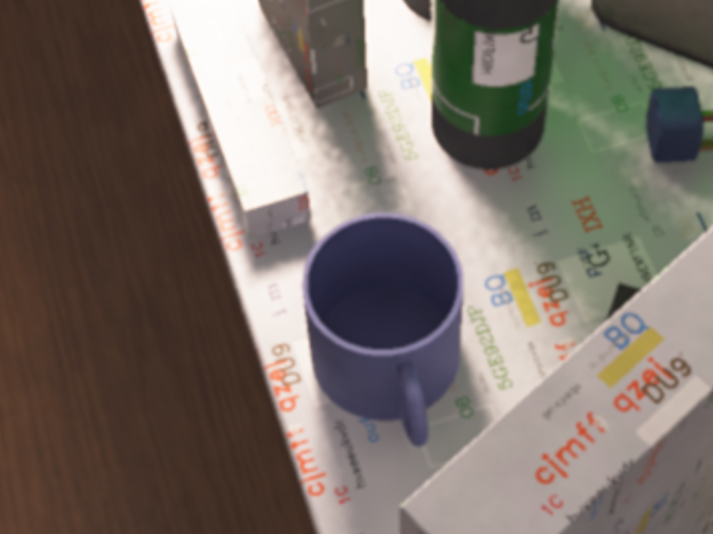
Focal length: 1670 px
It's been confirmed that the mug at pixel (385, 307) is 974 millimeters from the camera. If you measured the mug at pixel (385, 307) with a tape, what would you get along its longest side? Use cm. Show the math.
Depth ≈ 97.4 cm (given)
Endpoints: (383, 213), (383, 419)
Size in pixels = 419 - 213 = 206 px
Physical size = depth * size in pixels / focal length = 97.4 * 206 / 1670 = 12.0 cm
